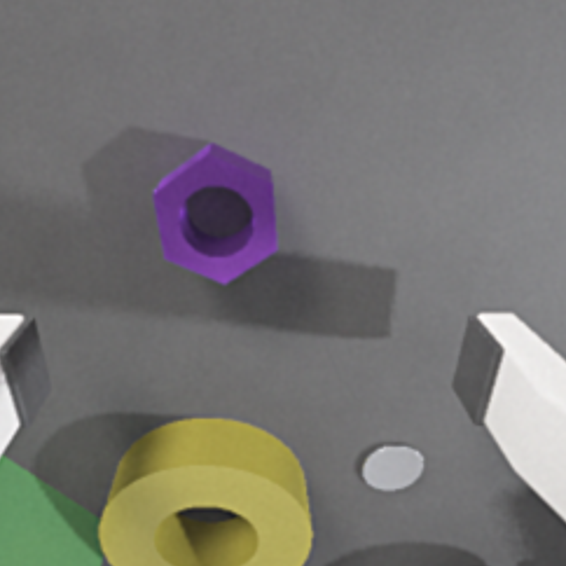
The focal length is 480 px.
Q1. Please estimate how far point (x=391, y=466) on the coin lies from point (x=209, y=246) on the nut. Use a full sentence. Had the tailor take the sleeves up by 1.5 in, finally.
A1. Taking depth into account, point (x=391, y=466) on the coin and point (x=209, y=246) on the nut are 3.8 in apart.

